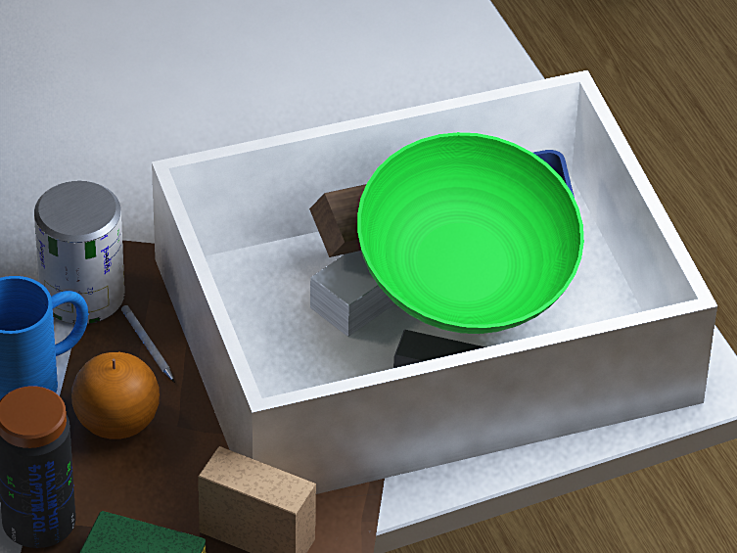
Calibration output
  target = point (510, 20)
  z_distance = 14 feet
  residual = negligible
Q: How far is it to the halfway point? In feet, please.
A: 7 feet
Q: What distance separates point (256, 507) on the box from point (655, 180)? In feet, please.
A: 5 feet
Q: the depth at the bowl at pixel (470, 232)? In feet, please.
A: 9 feet
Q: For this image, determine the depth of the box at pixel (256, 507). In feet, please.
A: 9 feet
